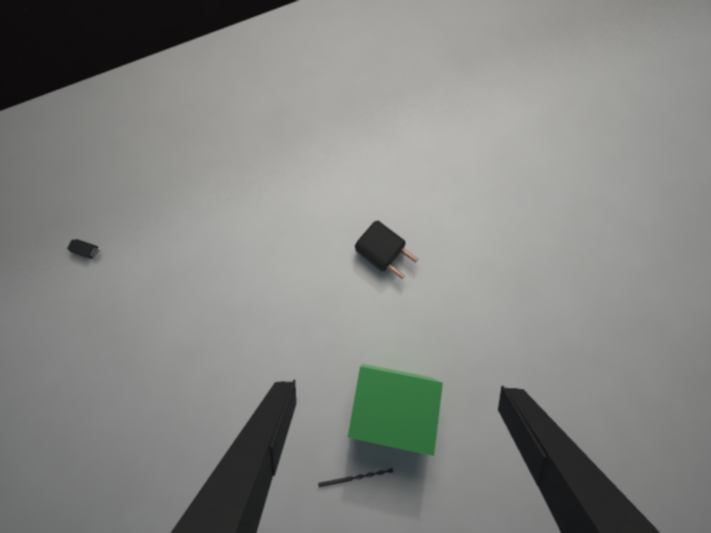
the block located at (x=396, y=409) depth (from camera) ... 9.4 inches
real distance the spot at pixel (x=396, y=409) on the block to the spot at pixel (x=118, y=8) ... 25.8 inches
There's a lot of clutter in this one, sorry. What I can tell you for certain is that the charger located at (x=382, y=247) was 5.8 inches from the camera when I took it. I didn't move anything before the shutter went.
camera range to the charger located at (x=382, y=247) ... 5.8 inches
